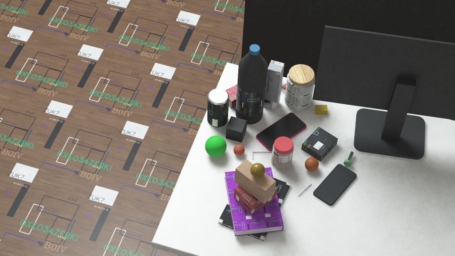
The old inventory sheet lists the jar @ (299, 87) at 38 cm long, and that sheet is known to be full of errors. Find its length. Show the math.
Depth ≈ 279.4 cm
Endpoints: (295, 110), (303, 64)
Span in the image = sqrt((303 - 295)^2 + (110 - 64)^2) = 47 px
Focal length ≈ 880 px
True span = depth * span in the image / focal length = 279.4 * 47 / 880 = 14.9 cm
